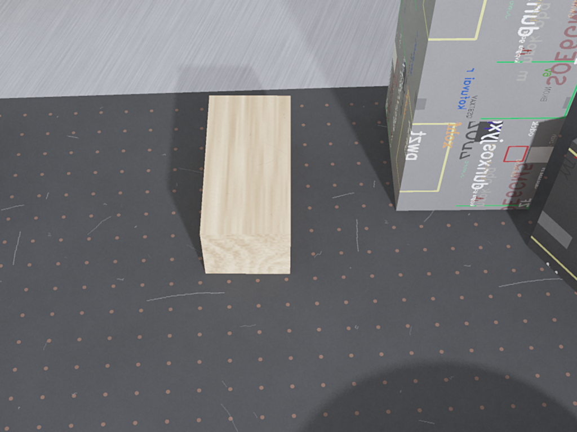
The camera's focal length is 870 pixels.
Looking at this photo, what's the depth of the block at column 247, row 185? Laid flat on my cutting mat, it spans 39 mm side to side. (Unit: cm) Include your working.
Actual size ≈ 3.9 cm (from the question)
Edges: (203, 184), (289, 184)
Size in the image = 289 - 203 = 86 px
Distance from the camera = focal length × actual size / size in the image = 870 × 3.9 / 86 = 39.5 cm
